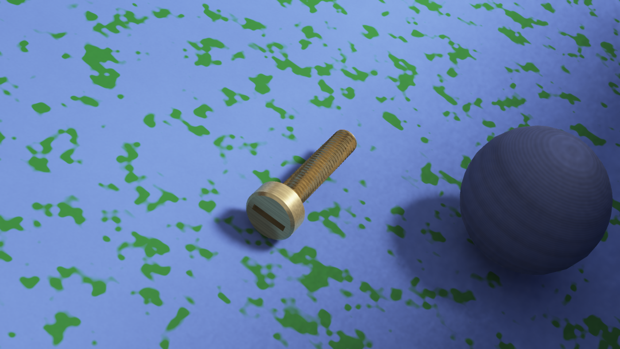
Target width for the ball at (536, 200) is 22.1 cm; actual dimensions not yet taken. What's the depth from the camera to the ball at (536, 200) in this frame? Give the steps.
True size ≈ 4.2 cm
Opposite edges: (459, 199), (612, 199)
Size in pixels = 612 − 459 = 153 px
Focal length ≈ 1010 px
Distance from the camera = focal length × true size ÷ size in pixels = 1010 × 4.2 ÷ 153 = 27.7 cm
